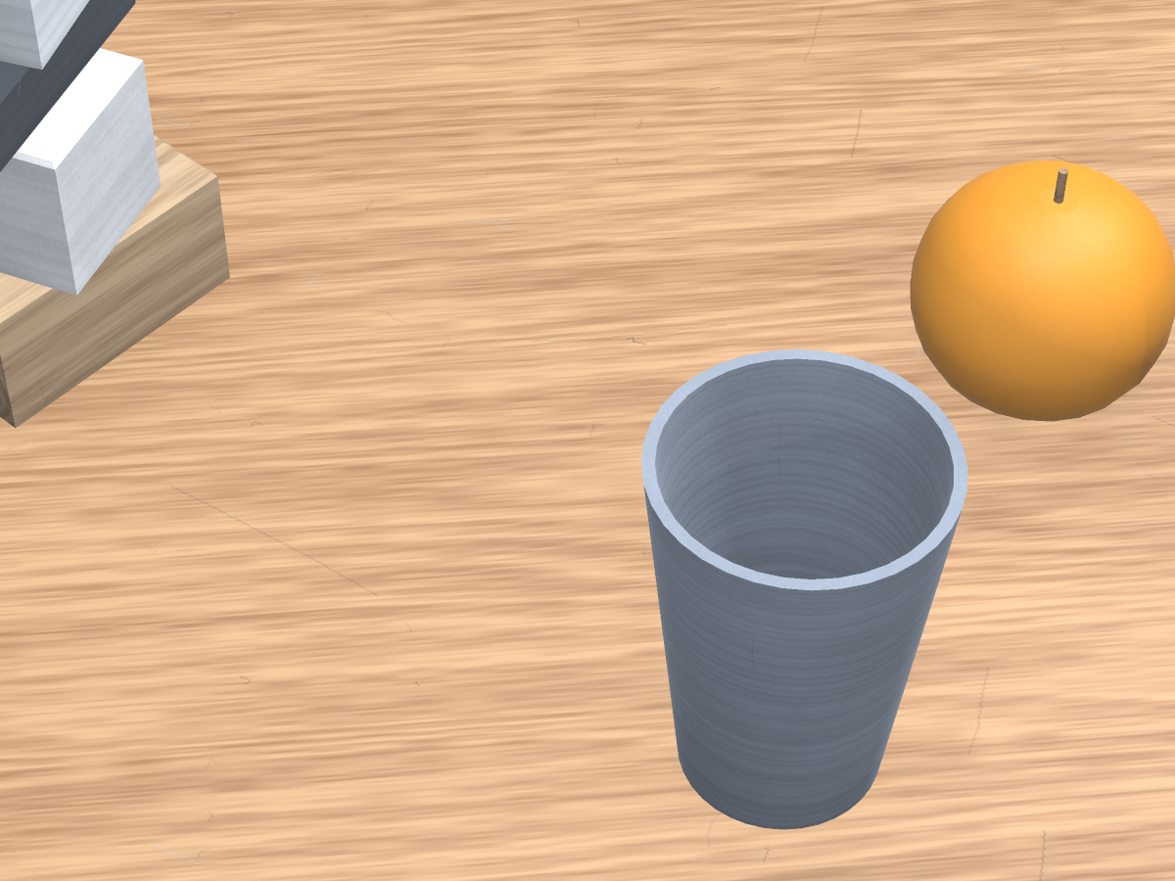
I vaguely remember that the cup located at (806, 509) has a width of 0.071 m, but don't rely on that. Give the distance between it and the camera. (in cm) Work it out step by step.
Physical size: about 6.4 cm
Opposite edges: (651, 542), (922, 629)
Size in the image = sqrt((922 - 651)^2 + (629 - 542)^2) = 285 px
Focal length: about 2850 px
Distance from the camera = focal length * physical size / size in the image = 2850 * 6.4 / 285 = 64.0 cm
